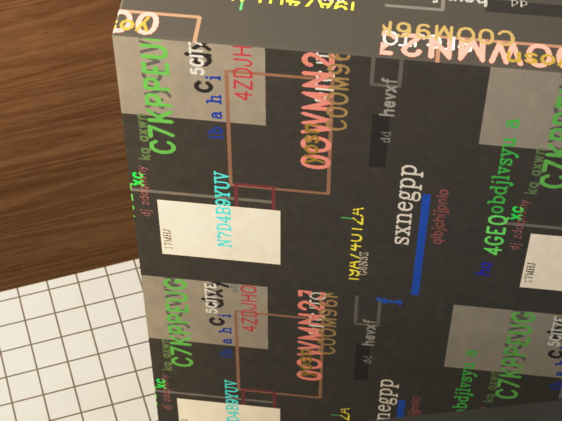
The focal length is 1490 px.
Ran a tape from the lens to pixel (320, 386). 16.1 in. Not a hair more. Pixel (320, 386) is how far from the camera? 16.1 in.
